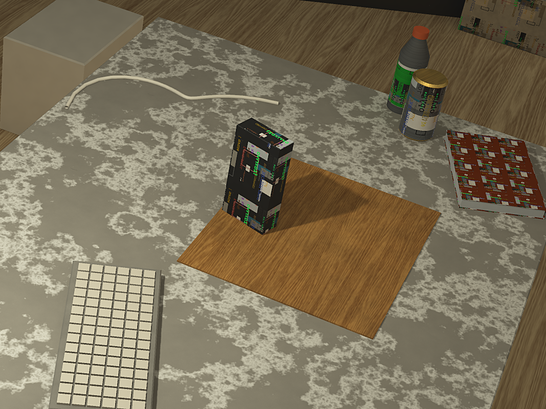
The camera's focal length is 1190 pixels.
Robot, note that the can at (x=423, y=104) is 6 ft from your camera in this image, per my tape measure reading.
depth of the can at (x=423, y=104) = 6 ft
